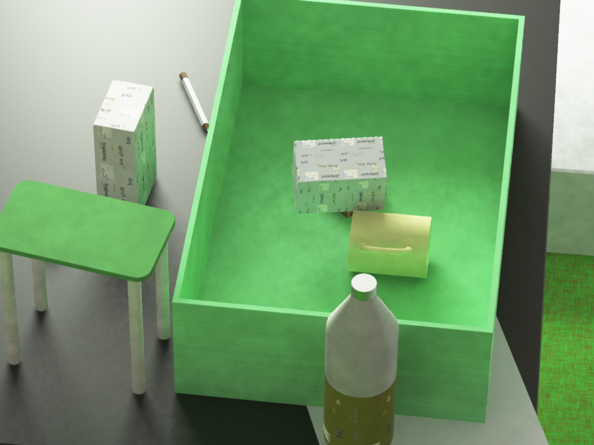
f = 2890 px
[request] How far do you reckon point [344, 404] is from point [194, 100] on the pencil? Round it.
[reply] 72 centimetres.
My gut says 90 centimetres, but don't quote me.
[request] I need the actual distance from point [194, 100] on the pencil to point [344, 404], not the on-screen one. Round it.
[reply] 72 centimetres.
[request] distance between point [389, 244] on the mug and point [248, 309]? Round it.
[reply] 30 centimetres.
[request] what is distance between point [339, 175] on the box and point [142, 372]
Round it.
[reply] 38 centimetres.
